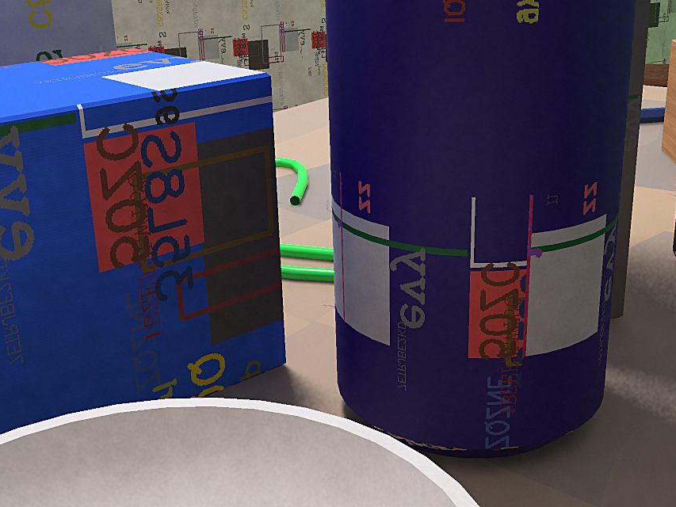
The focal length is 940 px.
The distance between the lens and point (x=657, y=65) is 72 inches.
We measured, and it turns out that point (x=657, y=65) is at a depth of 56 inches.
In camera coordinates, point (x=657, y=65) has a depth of 56 inches.
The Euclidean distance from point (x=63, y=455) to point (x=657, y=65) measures 56 inches.
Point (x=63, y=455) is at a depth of 5 inches.
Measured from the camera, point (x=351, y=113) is 6 inches away.
